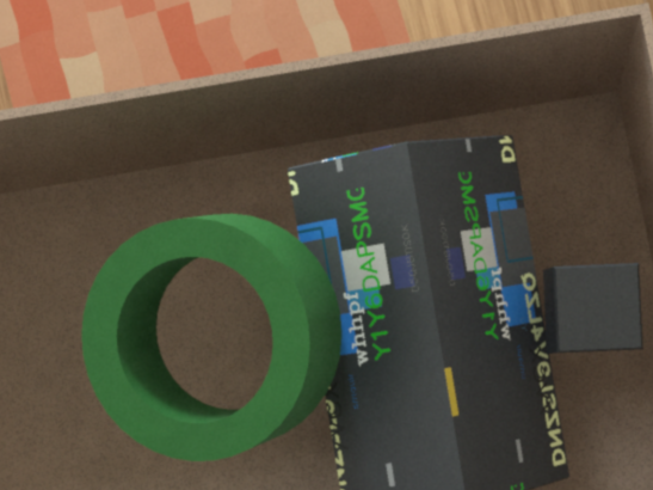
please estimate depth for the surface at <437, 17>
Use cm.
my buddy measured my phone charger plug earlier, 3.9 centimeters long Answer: The surface at <437, 17> sits about 114.9 centimeters away.
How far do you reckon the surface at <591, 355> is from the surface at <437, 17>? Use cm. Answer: ~20.1 centimeters
